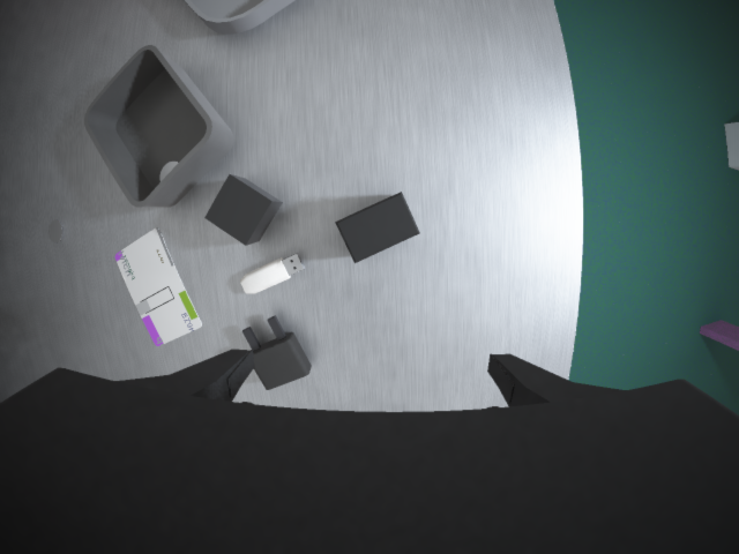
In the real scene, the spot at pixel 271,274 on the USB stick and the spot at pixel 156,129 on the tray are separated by 0.149 m, point to point.
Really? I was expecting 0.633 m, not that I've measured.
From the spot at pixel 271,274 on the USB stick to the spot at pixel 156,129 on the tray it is 0.149 m.
